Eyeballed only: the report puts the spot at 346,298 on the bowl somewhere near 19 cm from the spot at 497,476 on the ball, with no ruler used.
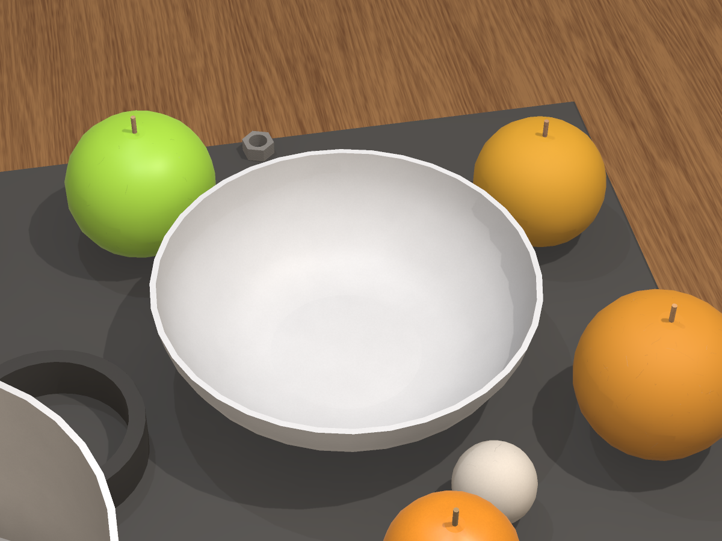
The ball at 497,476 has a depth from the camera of 73.6 cm.
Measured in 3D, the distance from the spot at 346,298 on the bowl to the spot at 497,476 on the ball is 16.1 cm.
